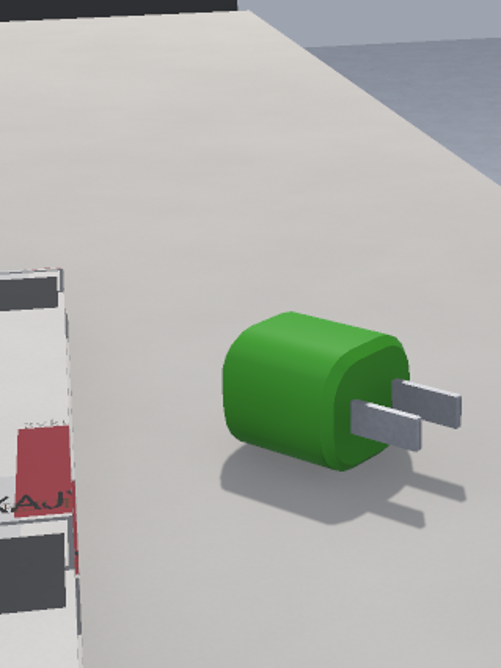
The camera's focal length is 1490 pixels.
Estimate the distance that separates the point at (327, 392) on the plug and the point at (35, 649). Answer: About 8.6 centimetres
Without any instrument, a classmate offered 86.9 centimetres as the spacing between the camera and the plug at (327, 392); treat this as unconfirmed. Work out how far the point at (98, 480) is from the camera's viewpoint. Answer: About 27.6 centimetres
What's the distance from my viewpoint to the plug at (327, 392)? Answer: About 26.4 centimetres
